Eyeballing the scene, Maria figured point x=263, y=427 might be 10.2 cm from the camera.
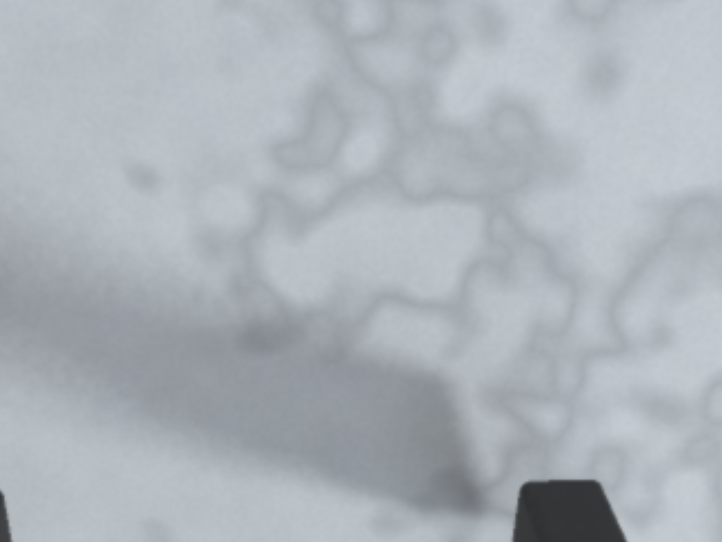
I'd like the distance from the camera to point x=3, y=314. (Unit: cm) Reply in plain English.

13.8 cm, roughly.

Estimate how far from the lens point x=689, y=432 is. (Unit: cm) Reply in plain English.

It's roughly 14.1 cm from the lens.

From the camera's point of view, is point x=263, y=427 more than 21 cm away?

No.

